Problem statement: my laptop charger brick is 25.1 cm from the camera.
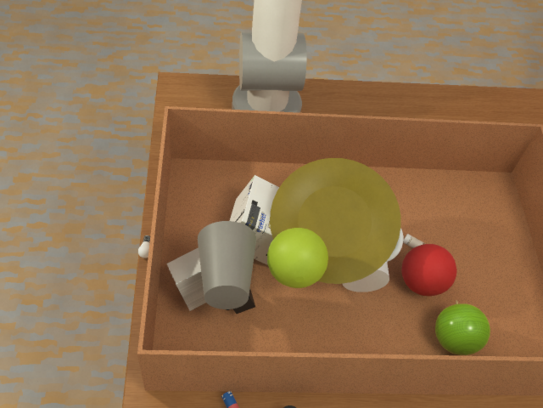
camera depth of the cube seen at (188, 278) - 86 cm
